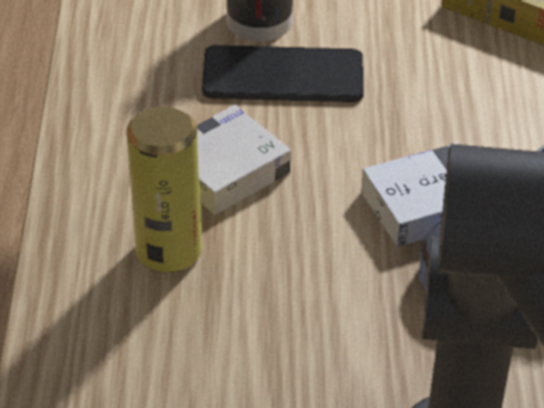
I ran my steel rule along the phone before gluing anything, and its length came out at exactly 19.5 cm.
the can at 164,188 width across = 7 cm.
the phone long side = 19.5 cm.
